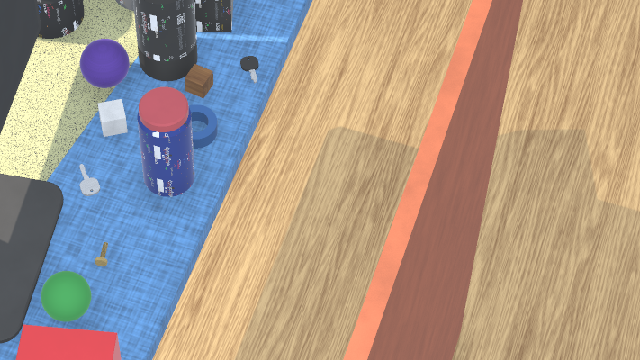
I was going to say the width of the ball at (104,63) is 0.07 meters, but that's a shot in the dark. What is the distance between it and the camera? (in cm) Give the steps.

Real size ≈ 6.1 cm
Edges: (80, 63), (129, 63)
Size in pixels = 129 − 80 = 49 px
Focal length ≈ 1550 px
Depth = focal length × real size / size in pixels = 1550 × 6.1 / 49 = 193.0 cm
